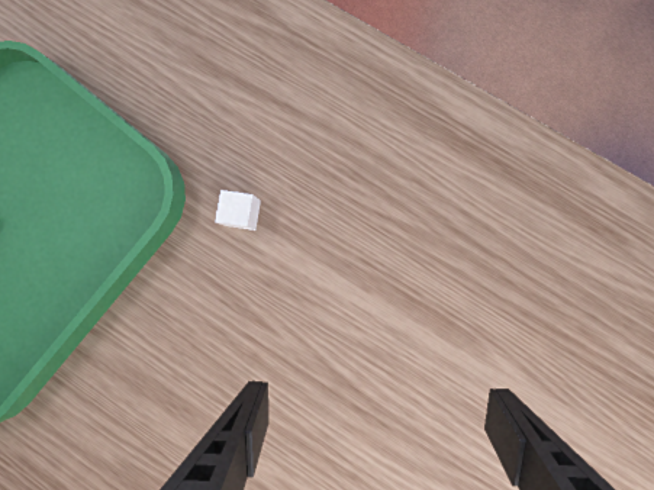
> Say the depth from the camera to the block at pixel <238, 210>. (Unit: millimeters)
296 millimeters
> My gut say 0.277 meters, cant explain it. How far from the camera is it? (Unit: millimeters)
296 millimeters
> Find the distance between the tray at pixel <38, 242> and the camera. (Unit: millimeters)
333 millimeters
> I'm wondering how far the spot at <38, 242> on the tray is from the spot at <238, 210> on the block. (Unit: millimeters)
186 millimeters
